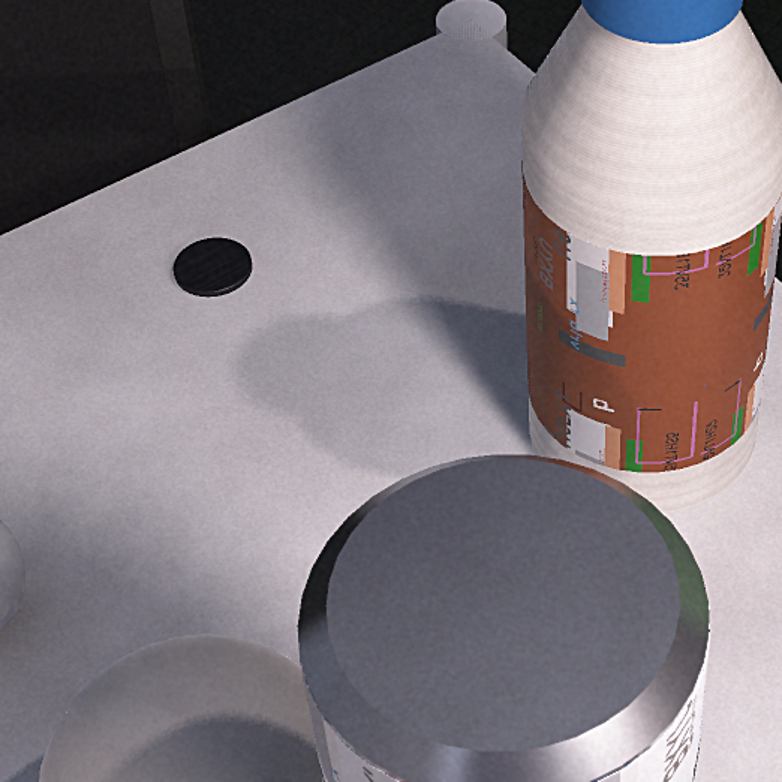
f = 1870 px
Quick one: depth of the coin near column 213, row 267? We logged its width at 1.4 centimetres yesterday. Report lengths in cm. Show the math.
True span = 1.4 cm, as given
Edges: (174, 267), (250, 267)
Span in the image = 250 − 174 = 76 px
Depth = focal length × true span / span in the image = 1870 × 1.4 / 76 = 34.4 cm
